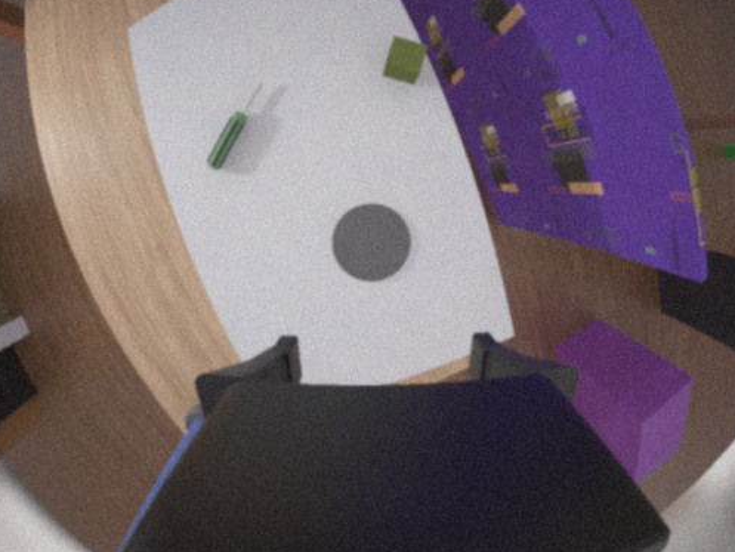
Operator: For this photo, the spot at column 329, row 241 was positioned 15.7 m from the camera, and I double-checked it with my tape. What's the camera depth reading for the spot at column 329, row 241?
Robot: That 15.7 m doesn't fit this picture. I'd estimate 15.7in.
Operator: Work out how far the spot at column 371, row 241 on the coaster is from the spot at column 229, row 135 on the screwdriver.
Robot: 8.6in
